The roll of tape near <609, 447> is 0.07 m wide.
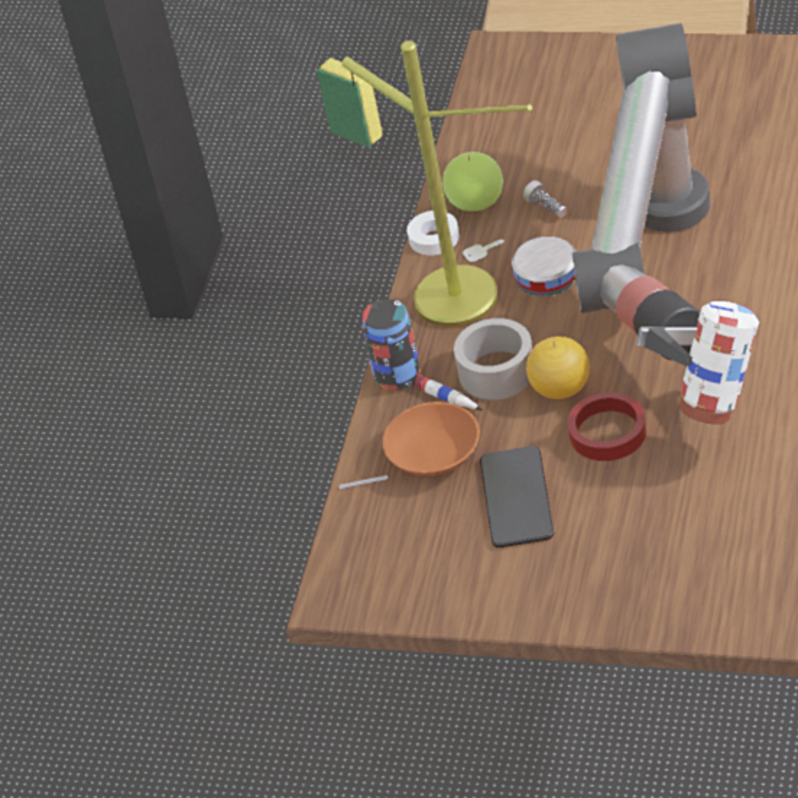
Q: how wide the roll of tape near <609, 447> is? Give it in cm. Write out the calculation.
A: Actual span = 7.0 cm (as stated)
Answer: 7.0 cm
